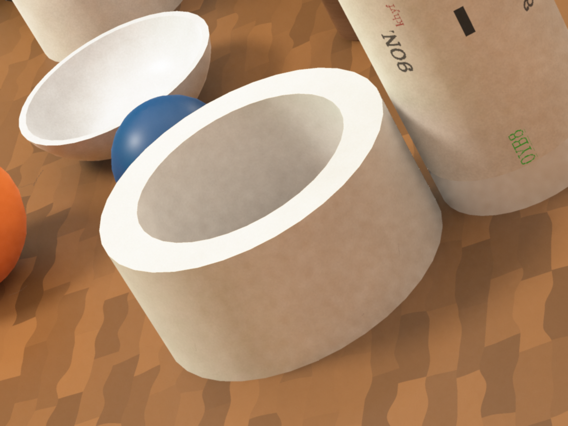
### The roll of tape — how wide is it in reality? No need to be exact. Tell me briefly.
4 inches, roughly.

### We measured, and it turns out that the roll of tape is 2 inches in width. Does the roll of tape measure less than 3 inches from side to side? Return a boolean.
True

